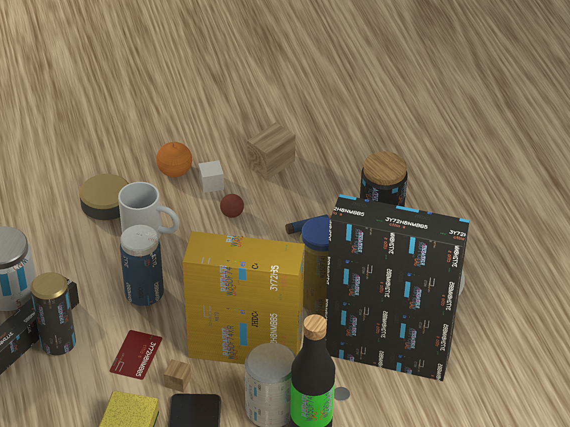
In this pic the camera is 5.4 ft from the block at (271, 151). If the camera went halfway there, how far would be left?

2.7 ft

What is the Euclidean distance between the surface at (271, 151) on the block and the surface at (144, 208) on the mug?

0.6 ft

